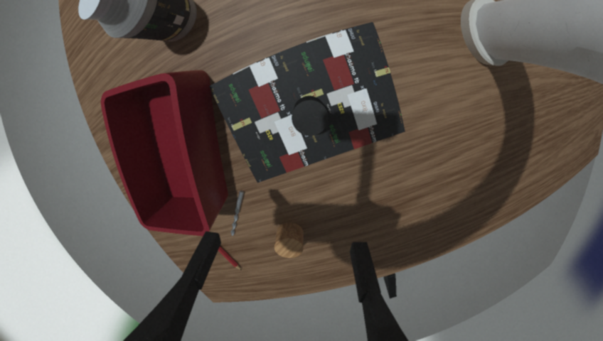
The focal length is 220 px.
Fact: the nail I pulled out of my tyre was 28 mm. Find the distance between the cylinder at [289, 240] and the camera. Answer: 271 mm
